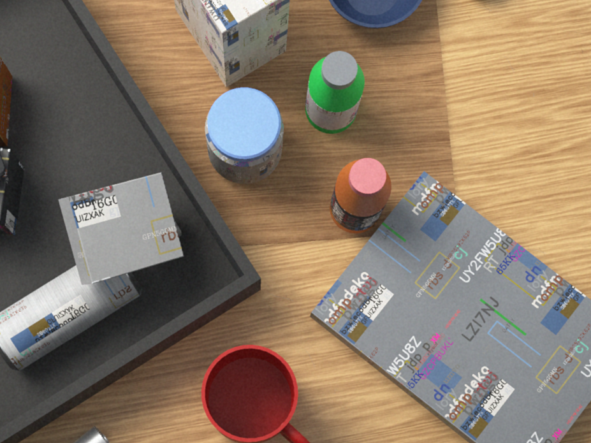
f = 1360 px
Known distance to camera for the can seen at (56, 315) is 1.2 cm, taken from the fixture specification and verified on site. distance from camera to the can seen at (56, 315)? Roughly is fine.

That 1.2 cm doesn't fit this picture. I'd estimate 1.18 meters.

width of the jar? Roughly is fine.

0.07 meters or so.

